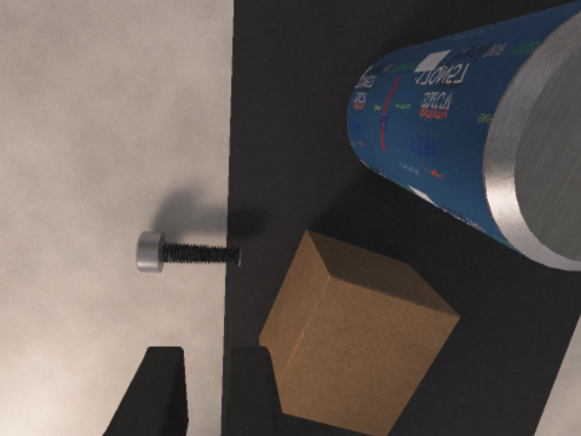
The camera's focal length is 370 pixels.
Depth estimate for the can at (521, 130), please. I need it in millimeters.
Roughly 85 millimeters
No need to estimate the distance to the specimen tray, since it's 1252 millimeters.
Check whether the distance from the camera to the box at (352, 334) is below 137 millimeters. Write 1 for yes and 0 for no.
0
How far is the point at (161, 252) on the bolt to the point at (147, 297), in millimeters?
Roughly 44 millimeters
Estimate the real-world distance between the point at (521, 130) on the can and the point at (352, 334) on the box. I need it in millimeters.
Roughly 118 millimeters
